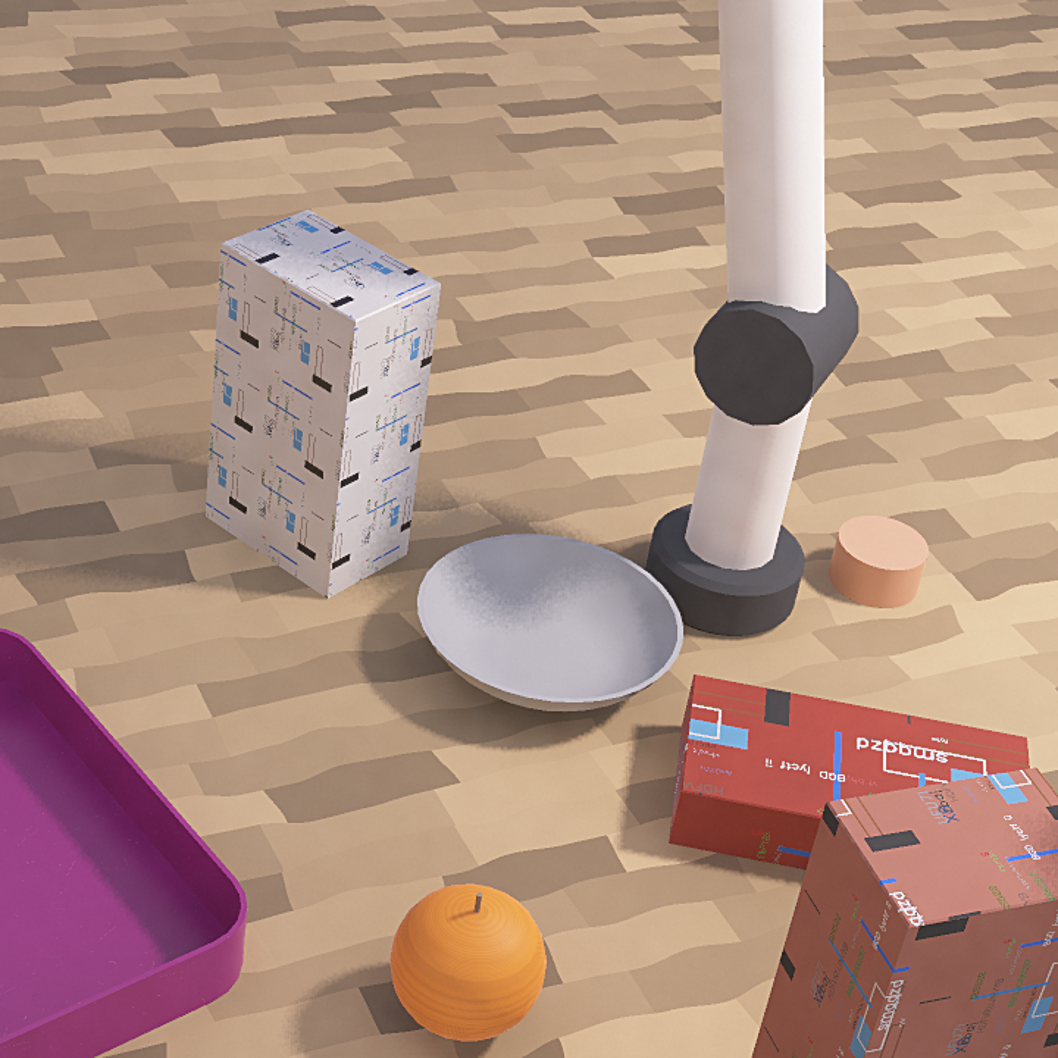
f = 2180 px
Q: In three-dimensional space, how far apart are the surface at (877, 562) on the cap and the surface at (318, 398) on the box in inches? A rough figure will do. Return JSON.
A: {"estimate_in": 13}
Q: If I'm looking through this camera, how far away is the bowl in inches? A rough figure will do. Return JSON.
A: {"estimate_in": 46}
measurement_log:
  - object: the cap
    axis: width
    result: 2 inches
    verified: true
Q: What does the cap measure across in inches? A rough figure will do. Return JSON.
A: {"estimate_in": 2}
